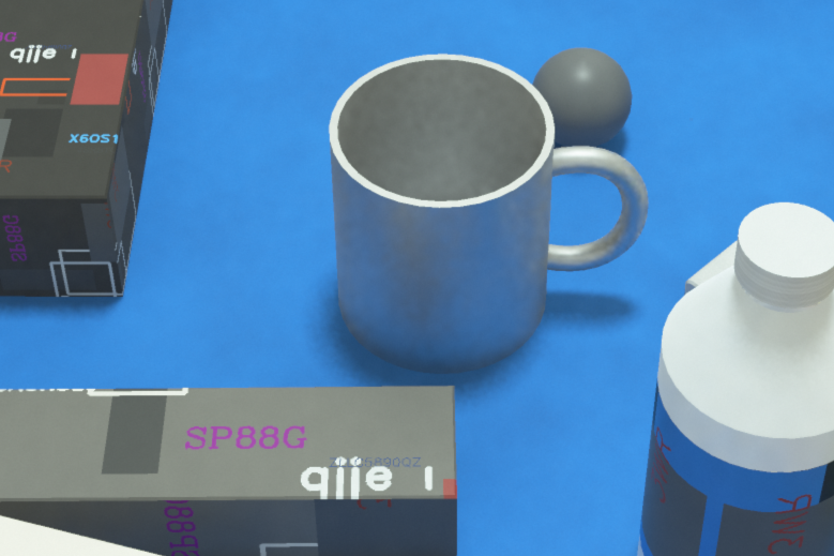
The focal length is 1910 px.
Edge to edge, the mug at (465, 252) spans 11.4 cm.
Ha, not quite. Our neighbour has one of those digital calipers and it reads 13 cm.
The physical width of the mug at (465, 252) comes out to 13 cm.
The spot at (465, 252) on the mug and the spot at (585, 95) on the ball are 14.9 cm apart.
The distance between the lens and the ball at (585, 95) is 90.2 cm.
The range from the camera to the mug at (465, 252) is 78.2 cm.
